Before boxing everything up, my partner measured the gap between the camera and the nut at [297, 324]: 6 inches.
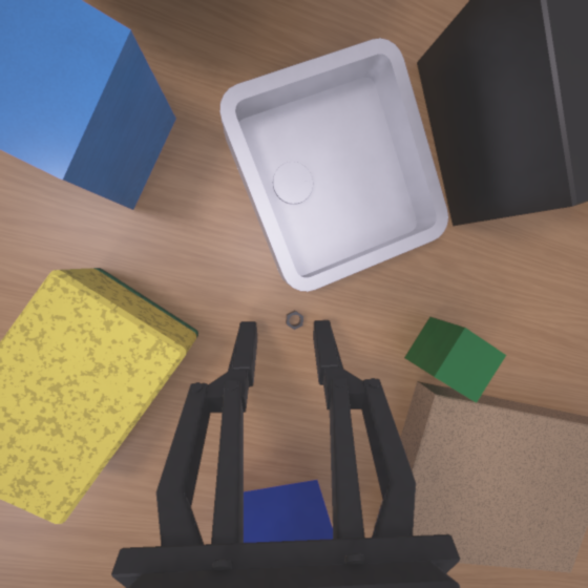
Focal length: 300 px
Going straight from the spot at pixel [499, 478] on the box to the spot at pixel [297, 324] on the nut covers 5.6 inches.
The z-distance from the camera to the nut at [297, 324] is 6 inches.
